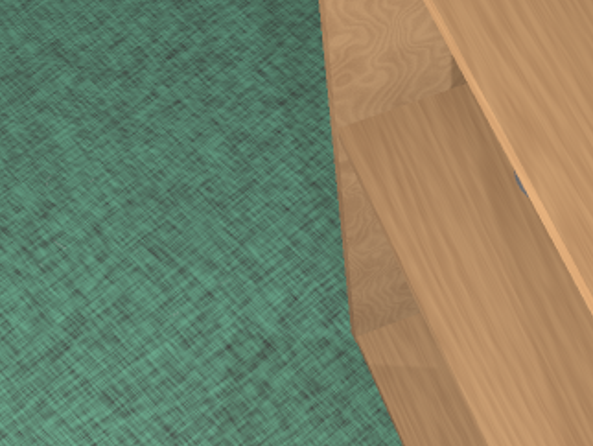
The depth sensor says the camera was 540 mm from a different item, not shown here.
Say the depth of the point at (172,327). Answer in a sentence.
The camera is separated from the point at (172,327) by 826 mm.

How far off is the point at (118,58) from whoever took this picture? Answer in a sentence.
The point at (118,58) has a depth from the camera of 923 mm.

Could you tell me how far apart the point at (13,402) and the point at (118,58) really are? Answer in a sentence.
Taking depth into account, the point at (13,402) and the point at (118,58) are 230 mm apart.

